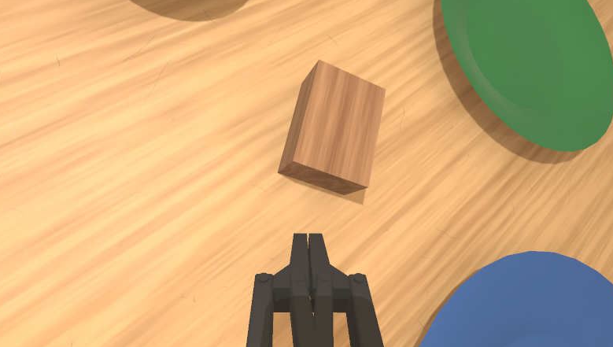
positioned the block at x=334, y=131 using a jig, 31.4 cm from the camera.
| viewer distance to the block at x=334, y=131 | 31.4 cm. |
